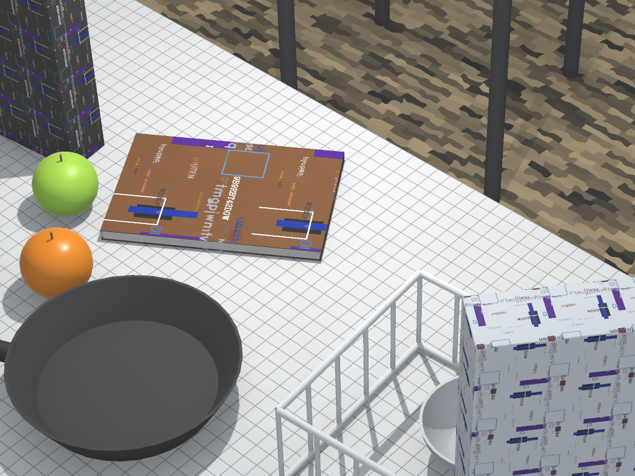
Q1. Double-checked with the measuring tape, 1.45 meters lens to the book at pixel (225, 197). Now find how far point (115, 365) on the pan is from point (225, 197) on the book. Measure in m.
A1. 0.19 meters.

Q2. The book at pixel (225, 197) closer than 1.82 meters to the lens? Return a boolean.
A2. True

